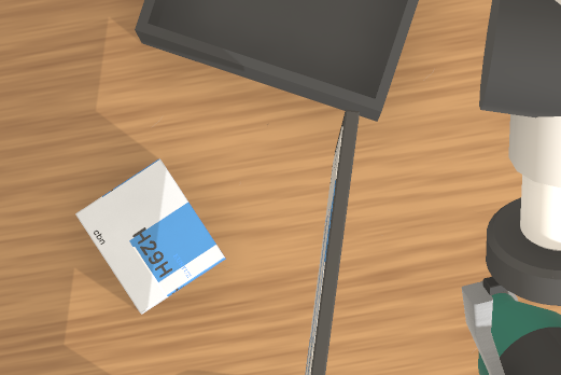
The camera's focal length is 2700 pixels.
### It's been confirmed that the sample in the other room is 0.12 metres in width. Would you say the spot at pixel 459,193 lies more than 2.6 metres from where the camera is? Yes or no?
no

